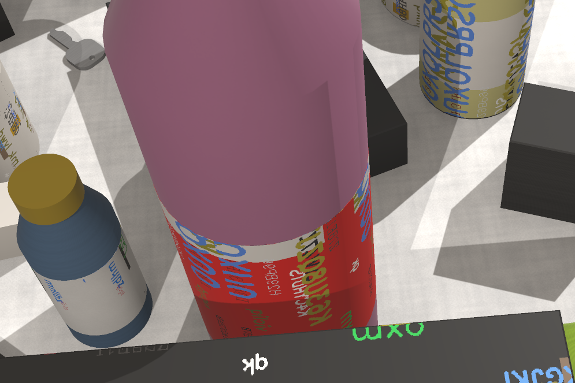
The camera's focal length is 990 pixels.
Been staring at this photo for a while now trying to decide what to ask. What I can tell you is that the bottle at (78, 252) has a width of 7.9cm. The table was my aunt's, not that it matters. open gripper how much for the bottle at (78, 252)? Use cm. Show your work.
Physical span ≈ 7.9 cm (your figure)
There's nothing to calculate: the width is 7.9 cm.
